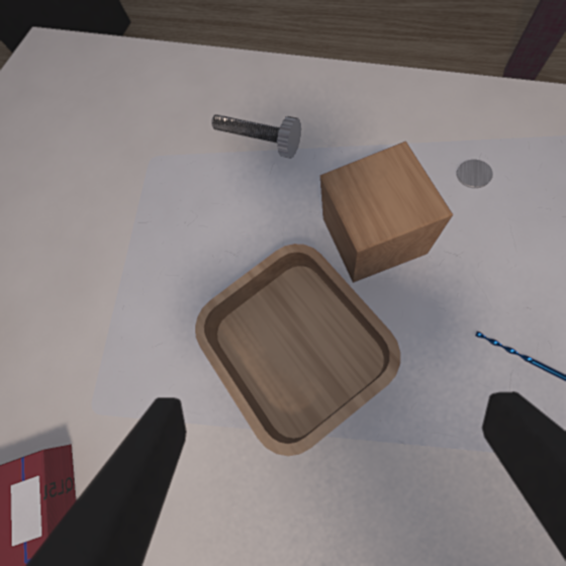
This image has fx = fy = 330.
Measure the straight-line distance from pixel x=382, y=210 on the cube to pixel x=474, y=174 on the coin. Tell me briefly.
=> approx 10.5 cm
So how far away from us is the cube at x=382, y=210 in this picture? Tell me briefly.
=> 17.5 cm.
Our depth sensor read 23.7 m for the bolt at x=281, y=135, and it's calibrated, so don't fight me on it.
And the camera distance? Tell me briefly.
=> That 23.7 m doesn't fit this picture. I'd estimate 23.7 cm.
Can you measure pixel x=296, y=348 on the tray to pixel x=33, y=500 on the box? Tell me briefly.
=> Around 17.1 cm, point to point.
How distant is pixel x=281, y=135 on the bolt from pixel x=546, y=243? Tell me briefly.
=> Roughly 19 cm in a straight line.
